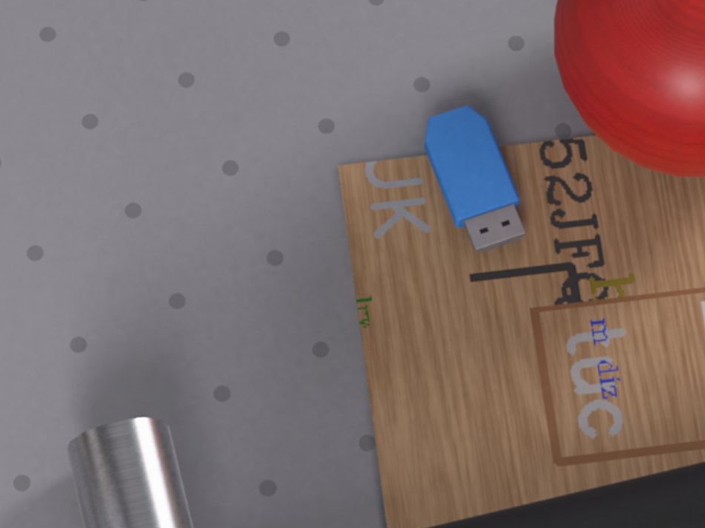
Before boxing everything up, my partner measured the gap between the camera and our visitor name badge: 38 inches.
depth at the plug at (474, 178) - 35.3 inches
